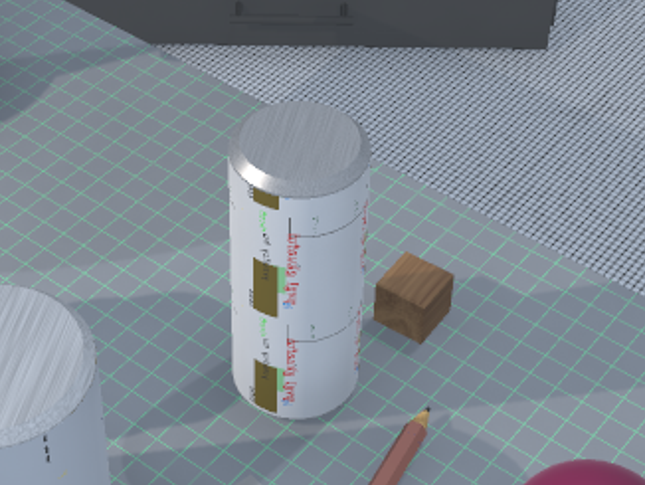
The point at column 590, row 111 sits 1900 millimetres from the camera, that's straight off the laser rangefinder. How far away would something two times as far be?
Going by the figure you gave, it's 3800 millimetres.
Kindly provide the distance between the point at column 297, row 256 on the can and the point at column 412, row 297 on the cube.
104 millimetres
